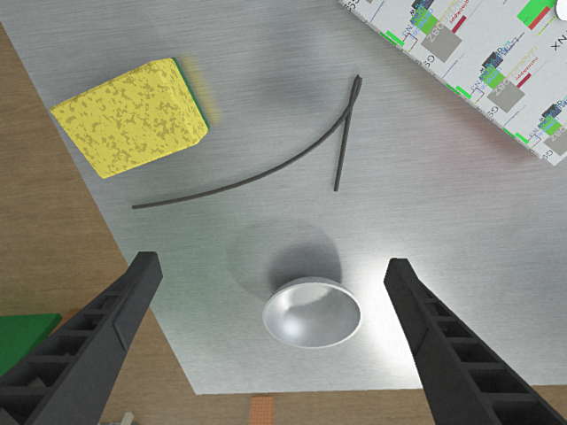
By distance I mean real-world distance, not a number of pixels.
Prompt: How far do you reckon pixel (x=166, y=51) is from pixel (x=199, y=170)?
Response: approximately 0.094 metres

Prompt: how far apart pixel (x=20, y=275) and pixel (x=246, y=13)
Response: approximately 1.881 metres

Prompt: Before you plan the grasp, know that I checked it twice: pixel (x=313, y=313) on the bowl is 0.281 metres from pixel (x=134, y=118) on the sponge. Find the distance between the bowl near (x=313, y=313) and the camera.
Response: approximately 0.35 metres

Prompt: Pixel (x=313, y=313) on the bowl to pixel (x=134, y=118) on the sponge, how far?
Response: 0.281 metres

